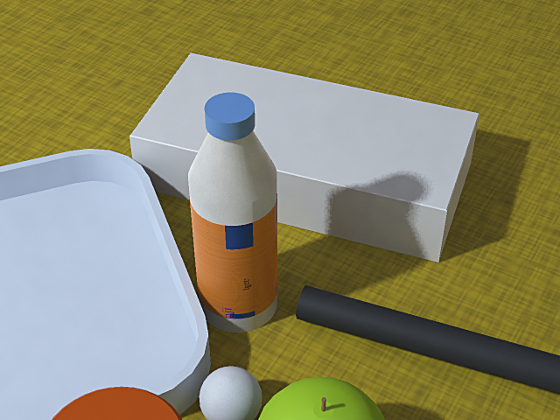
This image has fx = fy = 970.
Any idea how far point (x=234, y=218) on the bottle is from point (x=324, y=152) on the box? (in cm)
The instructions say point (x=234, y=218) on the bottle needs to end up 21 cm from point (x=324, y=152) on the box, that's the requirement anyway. 15.4
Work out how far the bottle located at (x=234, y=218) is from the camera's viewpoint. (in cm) 60.1
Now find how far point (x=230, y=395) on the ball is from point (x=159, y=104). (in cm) 27.7
